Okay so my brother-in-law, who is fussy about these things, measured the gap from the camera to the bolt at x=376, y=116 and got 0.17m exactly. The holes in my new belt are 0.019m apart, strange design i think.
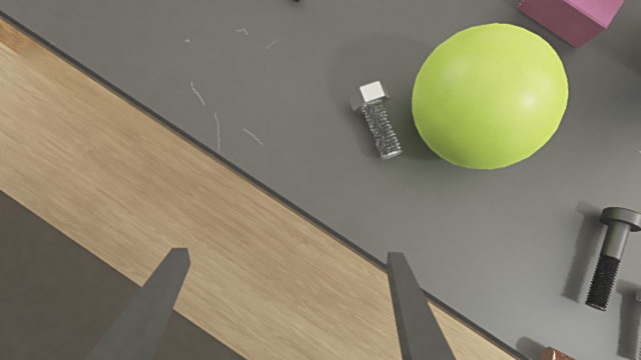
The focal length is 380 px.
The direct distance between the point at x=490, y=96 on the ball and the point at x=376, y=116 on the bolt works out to 0.053m.
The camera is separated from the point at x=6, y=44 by 1.008m.
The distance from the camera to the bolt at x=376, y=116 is 0.17m.
